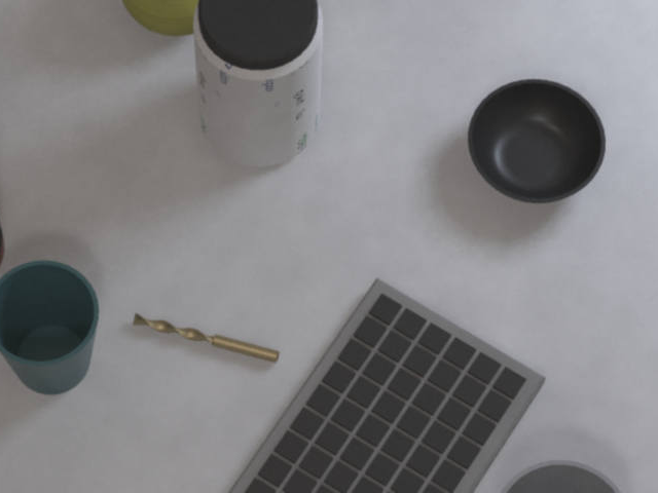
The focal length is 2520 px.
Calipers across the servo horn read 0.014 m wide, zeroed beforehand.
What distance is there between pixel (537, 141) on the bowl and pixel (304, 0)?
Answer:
0.22 m
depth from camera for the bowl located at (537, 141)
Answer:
1.72 m
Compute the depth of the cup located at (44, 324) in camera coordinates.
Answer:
1.65 m
